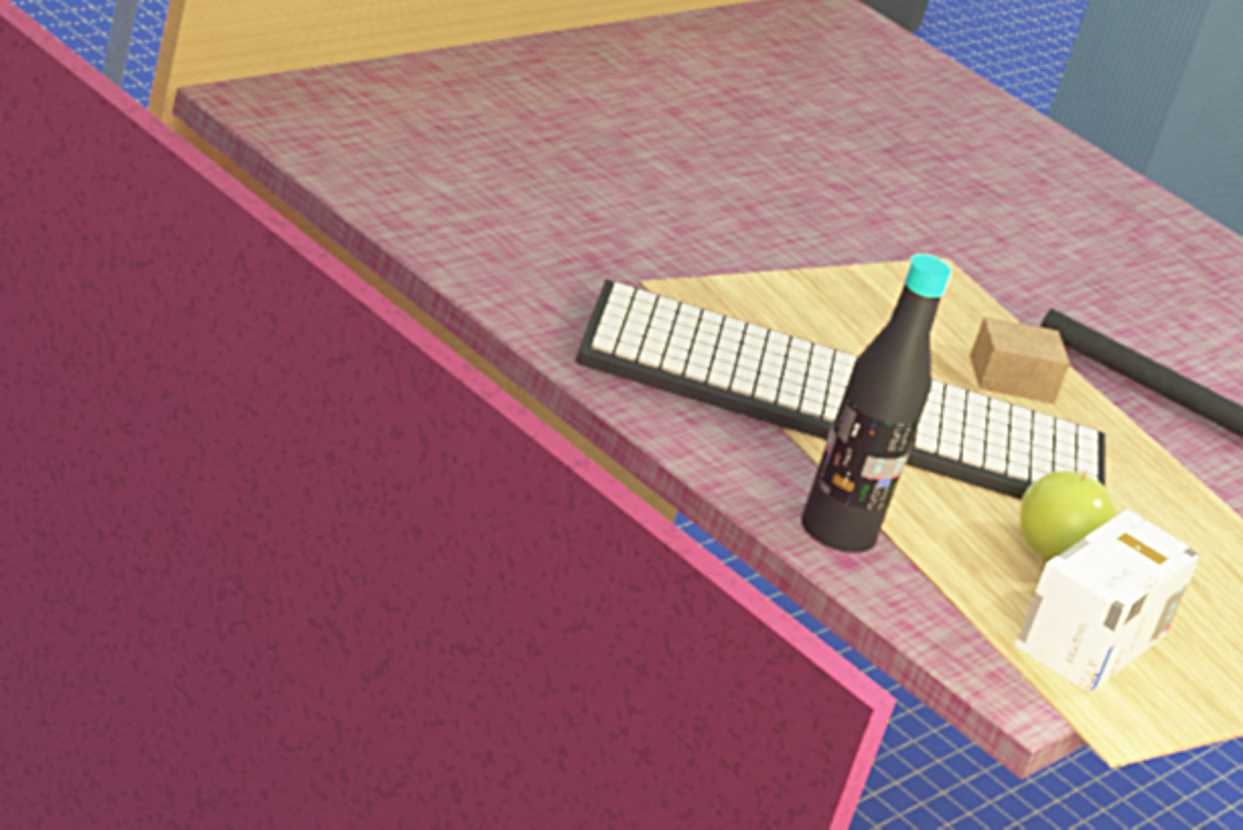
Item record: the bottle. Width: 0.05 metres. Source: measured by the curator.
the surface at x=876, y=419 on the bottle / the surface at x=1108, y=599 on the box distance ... 0.18 metres
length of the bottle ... 0.21 metres
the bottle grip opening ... 0.05 metres
